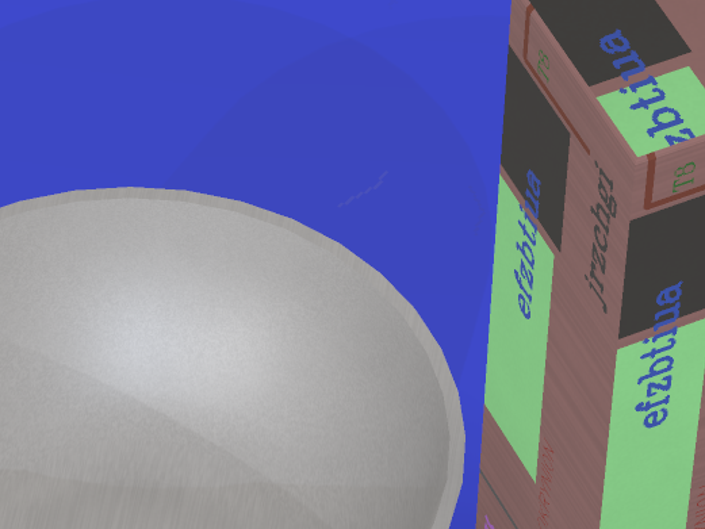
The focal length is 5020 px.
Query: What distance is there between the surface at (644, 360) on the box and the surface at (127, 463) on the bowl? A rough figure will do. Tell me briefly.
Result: Approximately 0.18 m.
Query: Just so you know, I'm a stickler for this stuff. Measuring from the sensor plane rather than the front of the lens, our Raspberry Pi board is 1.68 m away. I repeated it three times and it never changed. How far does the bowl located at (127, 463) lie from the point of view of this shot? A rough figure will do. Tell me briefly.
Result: Looks like 1.01 m.
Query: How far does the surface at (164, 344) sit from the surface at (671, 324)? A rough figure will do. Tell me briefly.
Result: Somewhere around 0.19 m.
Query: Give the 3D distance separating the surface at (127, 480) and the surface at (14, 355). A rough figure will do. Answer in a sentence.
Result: The distance is about 0.03 m.
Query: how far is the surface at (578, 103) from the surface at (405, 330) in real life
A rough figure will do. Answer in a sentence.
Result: It's about 0.16 m.
